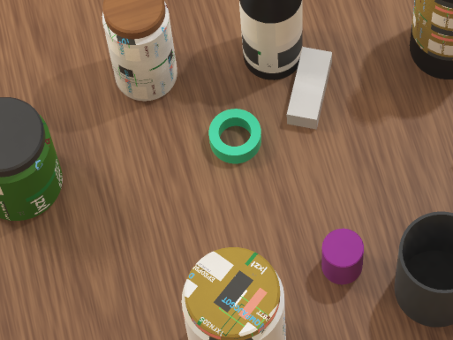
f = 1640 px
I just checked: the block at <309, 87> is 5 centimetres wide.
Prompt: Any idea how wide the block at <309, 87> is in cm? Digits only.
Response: 5

